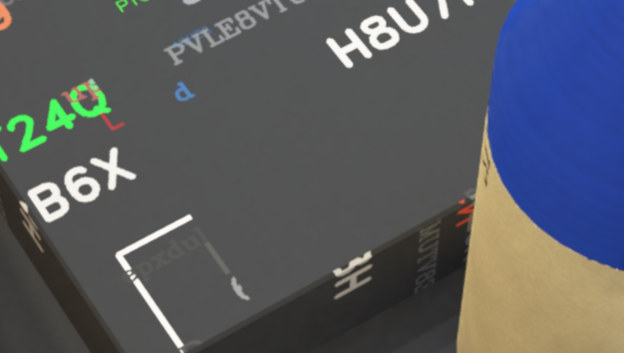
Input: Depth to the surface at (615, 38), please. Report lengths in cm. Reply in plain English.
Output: Looks like 27.9 cm.
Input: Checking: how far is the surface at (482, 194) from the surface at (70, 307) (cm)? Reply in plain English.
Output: Roughly 10.5 cm in a straight line.
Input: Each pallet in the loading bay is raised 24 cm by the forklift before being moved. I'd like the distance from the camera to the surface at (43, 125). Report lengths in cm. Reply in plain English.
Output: 39.7 cm or so.
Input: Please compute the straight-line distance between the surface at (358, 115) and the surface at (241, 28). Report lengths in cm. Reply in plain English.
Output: Around 3.3 cm, point to point.
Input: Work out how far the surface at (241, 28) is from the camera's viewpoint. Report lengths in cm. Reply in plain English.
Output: The depth is 41.1 cm.
